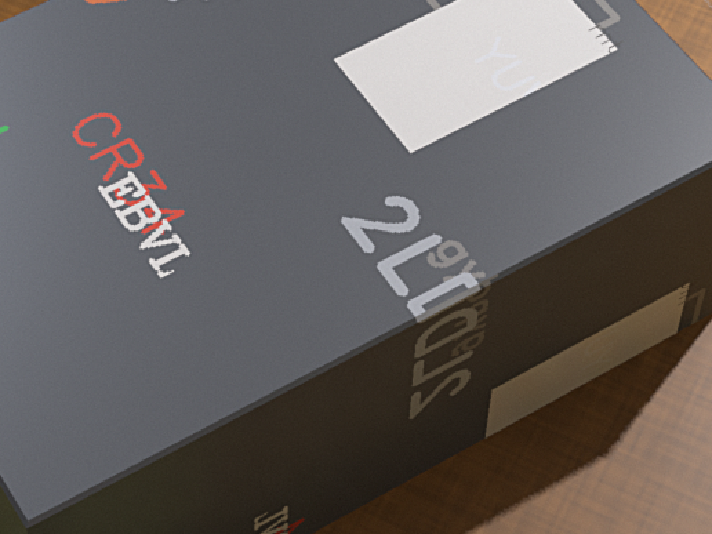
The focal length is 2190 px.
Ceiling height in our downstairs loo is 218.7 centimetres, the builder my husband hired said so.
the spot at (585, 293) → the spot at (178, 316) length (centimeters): 8.2
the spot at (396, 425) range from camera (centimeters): 41.8
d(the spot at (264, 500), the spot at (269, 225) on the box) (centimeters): 5.1
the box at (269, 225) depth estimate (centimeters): 40.1
